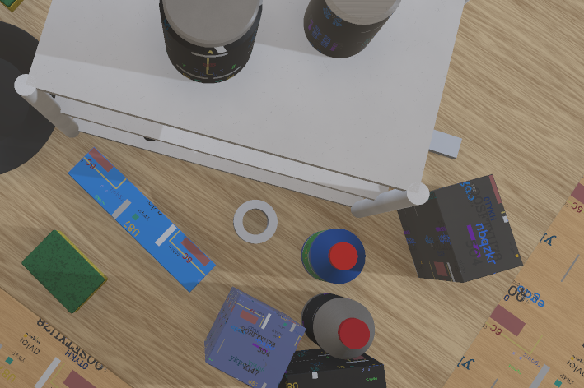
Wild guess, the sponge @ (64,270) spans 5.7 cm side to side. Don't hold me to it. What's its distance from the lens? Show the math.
Physical span ≈ 5.9 cm
Edge pixels: (46, 289), (82, 253)
Span in the image = √((82 - 46)² + (289 - 253)²) = 51 px
Focal length ≈ 830 px
Depth = focal length · physical span / span in the image = 830 · 5.9 / 51 = 96.0 cm
